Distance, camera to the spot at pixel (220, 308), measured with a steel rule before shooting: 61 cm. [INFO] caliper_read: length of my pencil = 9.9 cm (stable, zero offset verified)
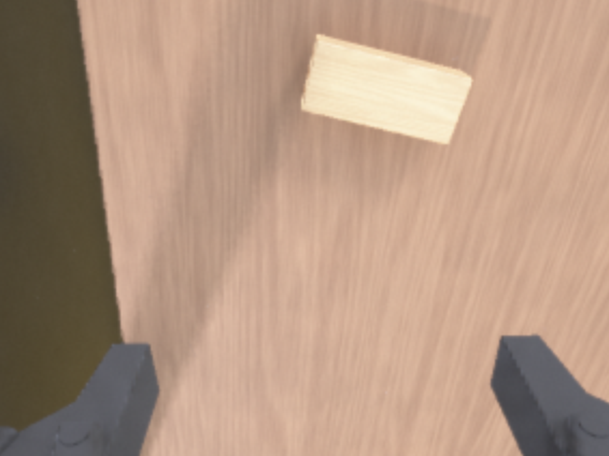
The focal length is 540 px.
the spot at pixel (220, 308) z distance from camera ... 61 cm
